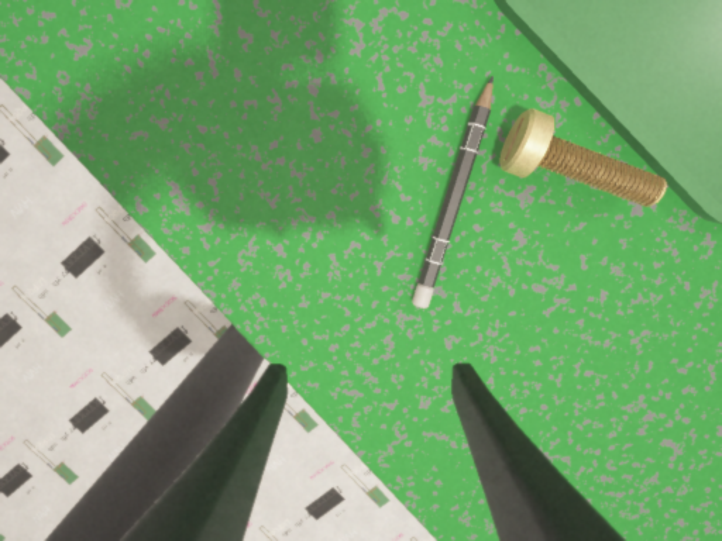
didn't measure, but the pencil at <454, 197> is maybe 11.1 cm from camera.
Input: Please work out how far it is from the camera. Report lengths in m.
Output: Relative to the camera, the pencil at <454, 197> sits at a depth of 0.227 meters.
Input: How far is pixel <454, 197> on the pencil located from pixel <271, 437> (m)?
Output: Going straight from pixel <454, 197> on the pencil to pixel <271, 437> covers 0.162 meters.
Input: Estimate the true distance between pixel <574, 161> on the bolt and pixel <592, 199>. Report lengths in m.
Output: The direct distance between pixel <574, 161> on the bolt and pixel <592, 199> works out to 0.037 meters.
